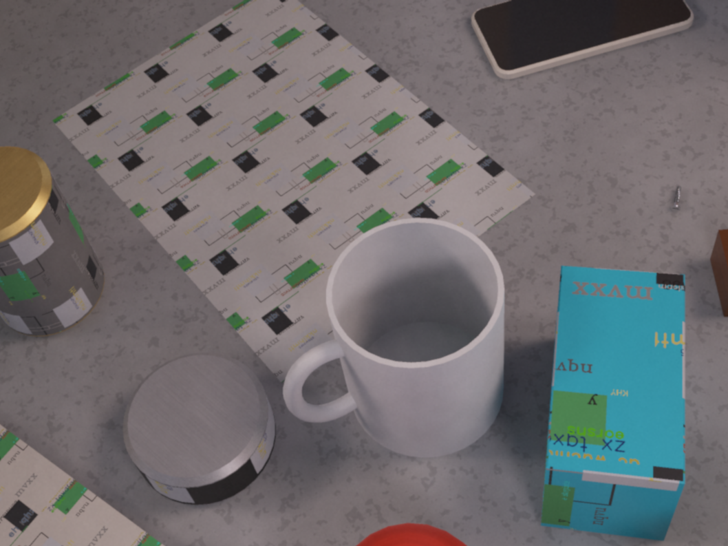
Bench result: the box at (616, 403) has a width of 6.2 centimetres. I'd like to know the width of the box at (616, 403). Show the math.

Actual size ≈ 6.2 cm (as stated)
So the width is 6.2 cm.
